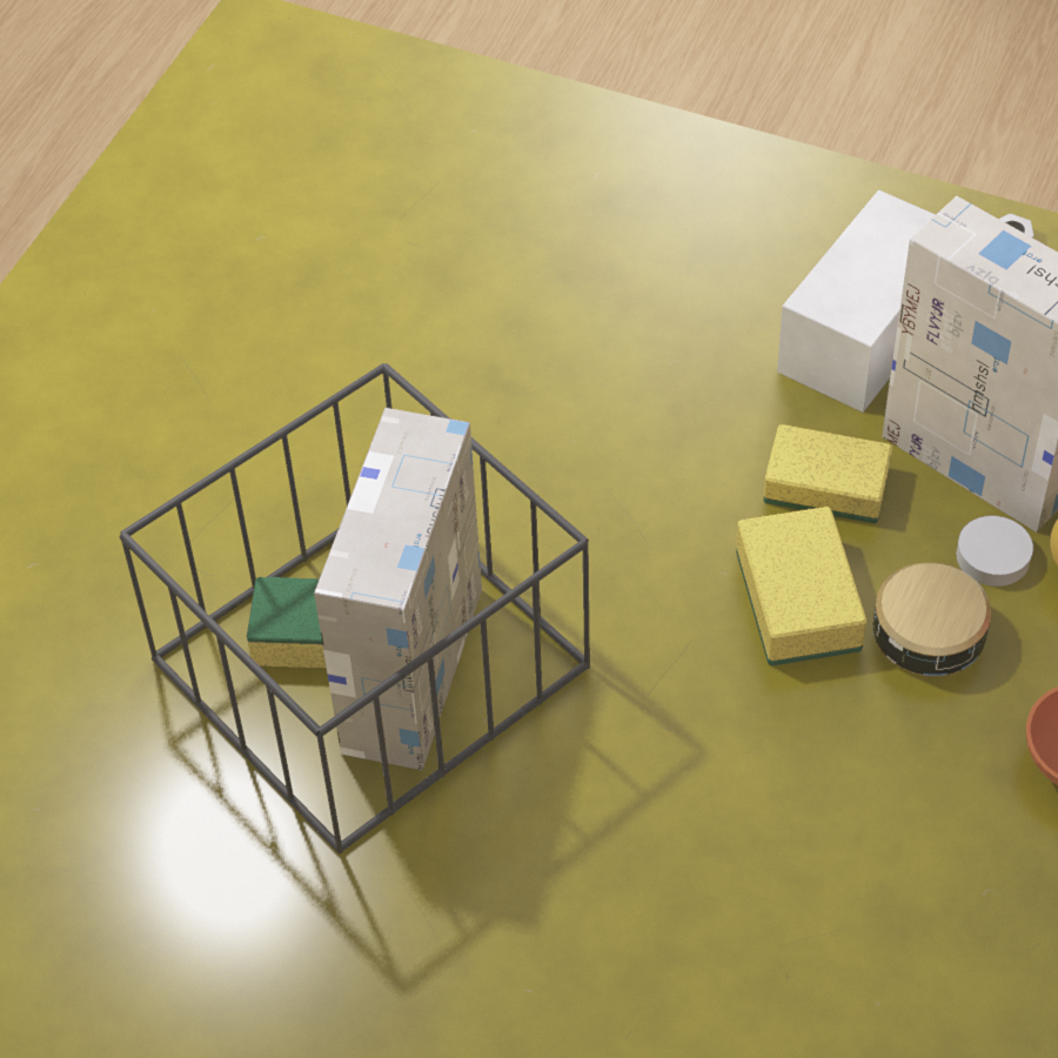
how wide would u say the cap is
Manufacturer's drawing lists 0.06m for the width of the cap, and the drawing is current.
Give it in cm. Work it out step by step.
Real size = 6.0 cm (given)
So the width is 6.0 cm.
